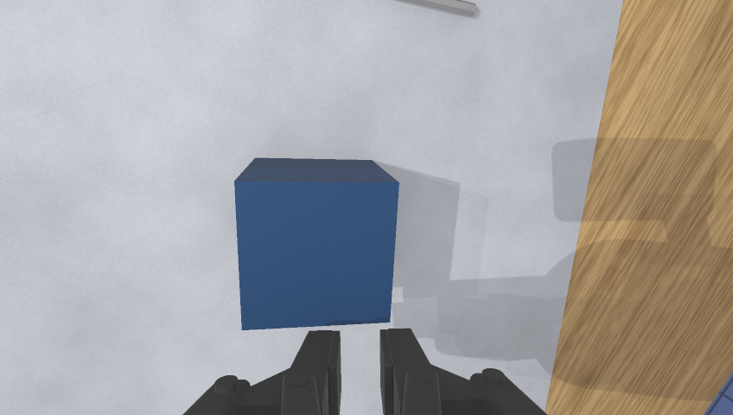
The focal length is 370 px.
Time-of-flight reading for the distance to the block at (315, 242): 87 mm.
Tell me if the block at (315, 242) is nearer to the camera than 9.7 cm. Yes
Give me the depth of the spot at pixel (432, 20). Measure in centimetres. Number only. 11.3
